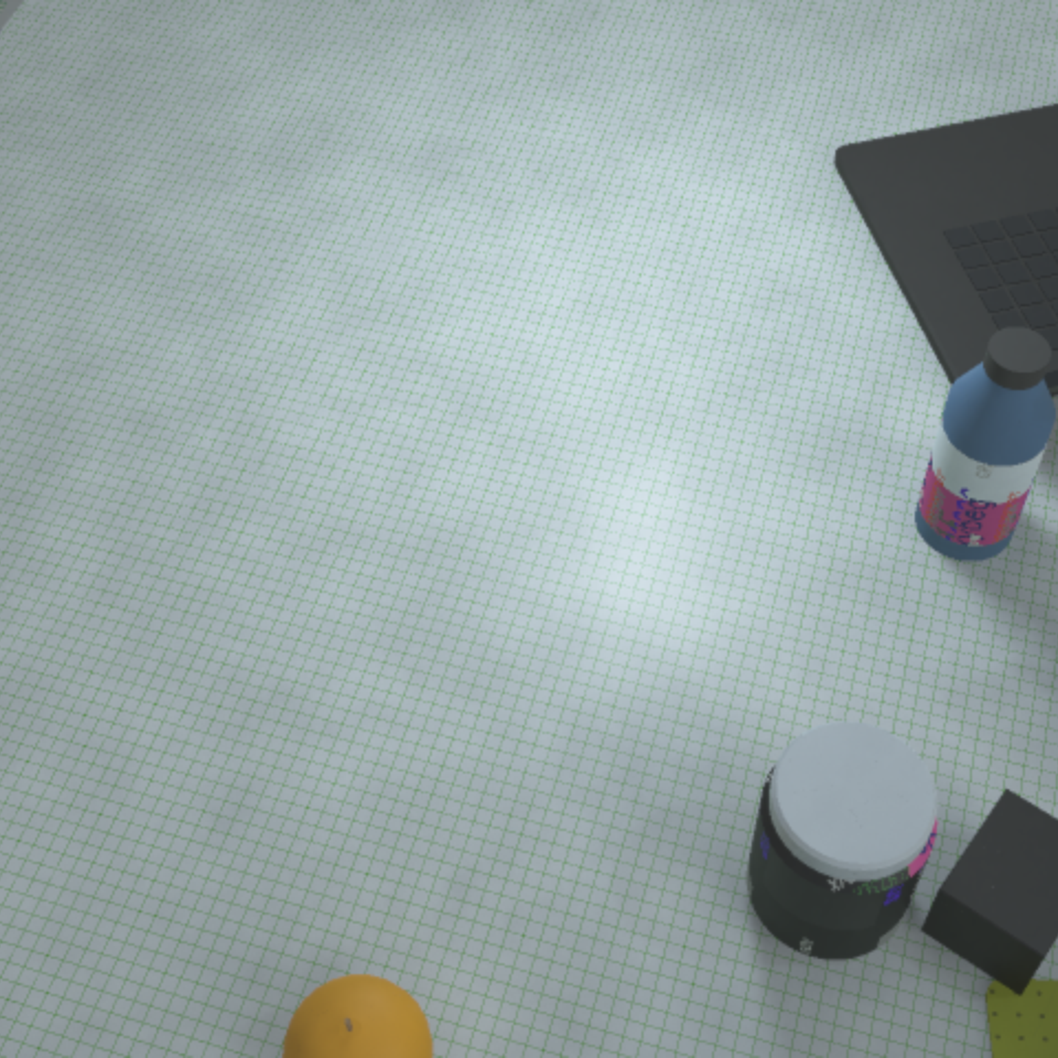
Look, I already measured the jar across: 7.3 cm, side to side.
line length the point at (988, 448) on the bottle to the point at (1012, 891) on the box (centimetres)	22
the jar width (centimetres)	7.3
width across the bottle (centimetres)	5.3
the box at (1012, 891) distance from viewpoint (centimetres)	72.1
